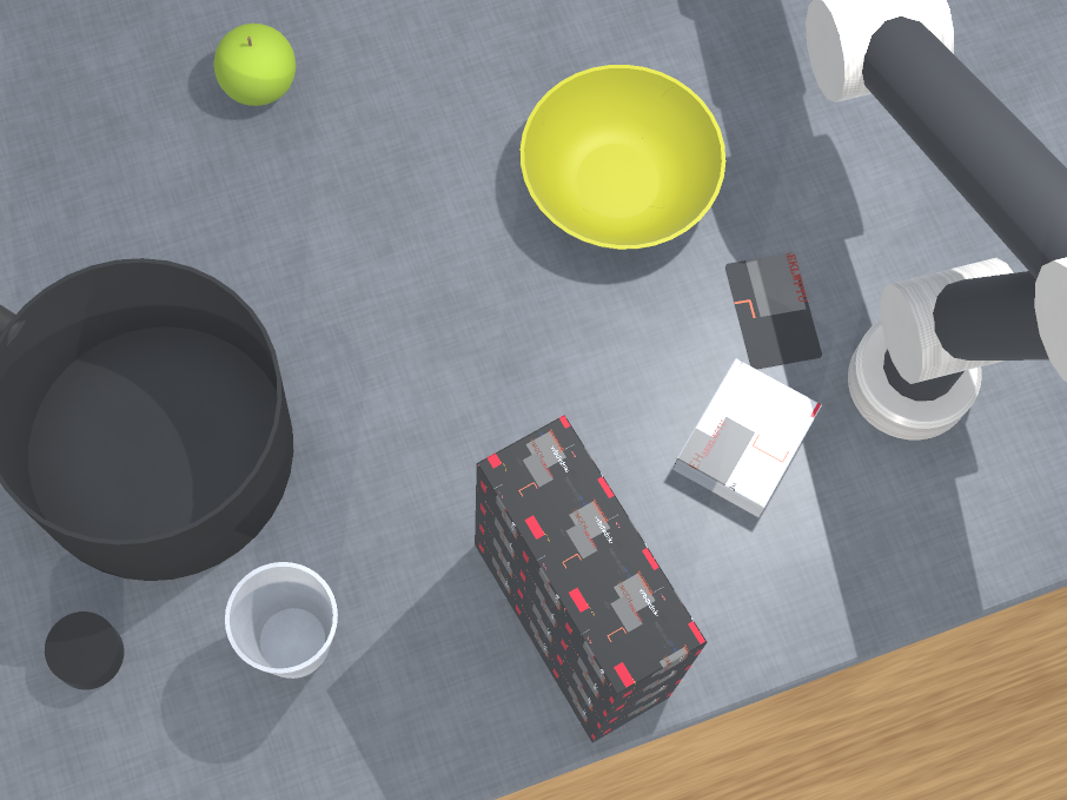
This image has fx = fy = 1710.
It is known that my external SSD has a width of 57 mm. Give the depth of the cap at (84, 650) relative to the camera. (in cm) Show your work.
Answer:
Real size ≈ 5.4 cm
Opposite edges: (56, 623), (111, 678)
Apparent size = √((111 − 56)² + (678 − 623)²) = 78 px
Distance = focal length × real size / apparent size = 1710 × 5.4 / 78 = 118.4 cm
